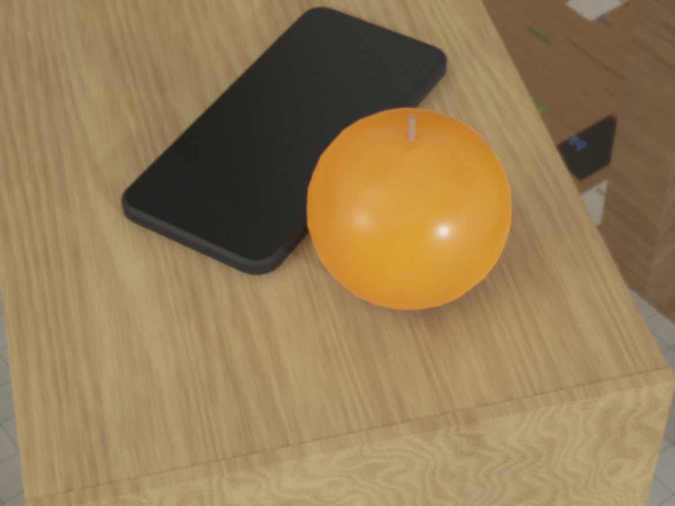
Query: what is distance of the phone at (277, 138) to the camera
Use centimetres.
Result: Around 59.9 cm
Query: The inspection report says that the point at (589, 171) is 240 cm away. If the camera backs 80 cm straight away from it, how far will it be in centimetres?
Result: 320 cm
